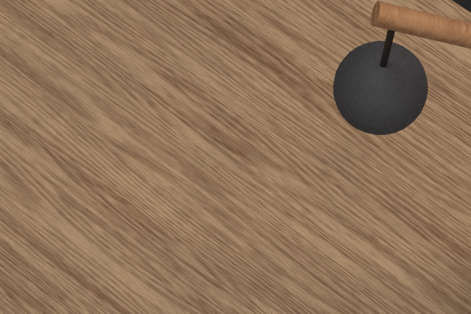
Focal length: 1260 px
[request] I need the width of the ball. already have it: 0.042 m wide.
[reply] 0.042 m
